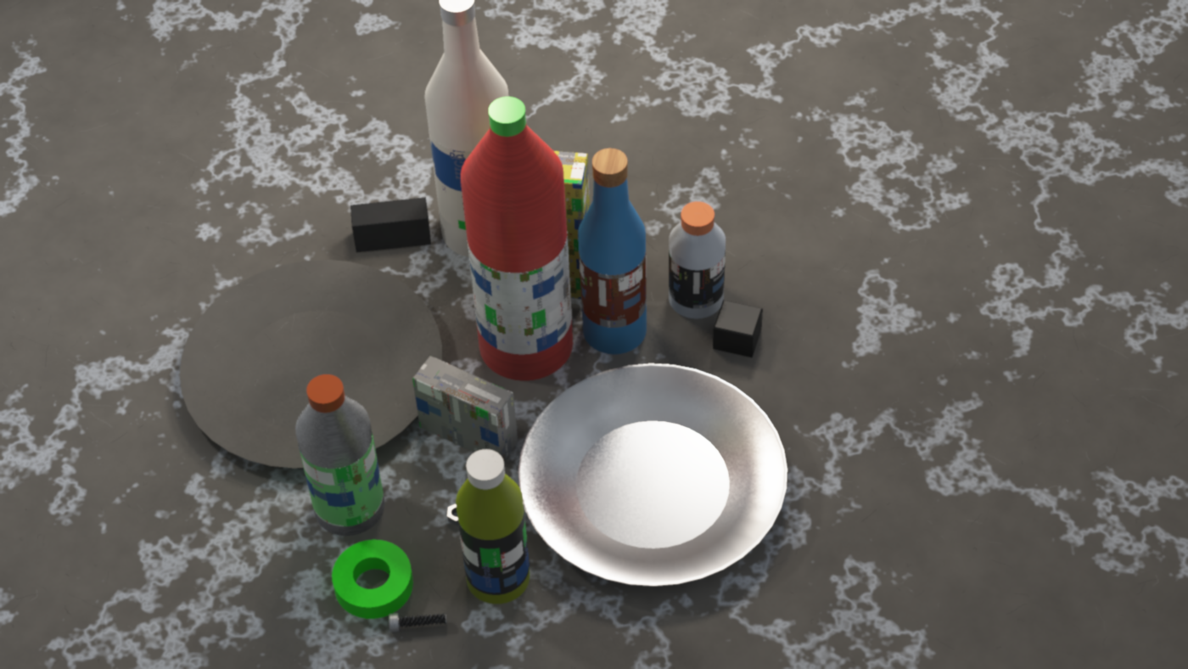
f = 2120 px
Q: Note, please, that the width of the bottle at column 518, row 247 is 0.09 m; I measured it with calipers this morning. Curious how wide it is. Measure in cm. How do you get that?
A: Physical span = 9.0 cm (from the question)
Answer: 9.0 cm
